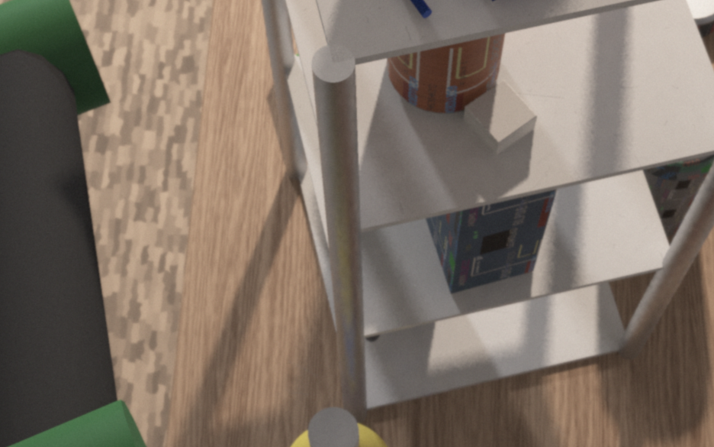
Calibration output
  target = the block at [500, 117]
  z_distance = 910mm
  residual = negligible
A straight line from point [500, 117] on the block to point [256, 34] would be 636mm long.
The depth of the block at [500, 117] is 910mm.
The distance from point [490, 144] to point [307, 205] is 509mm.
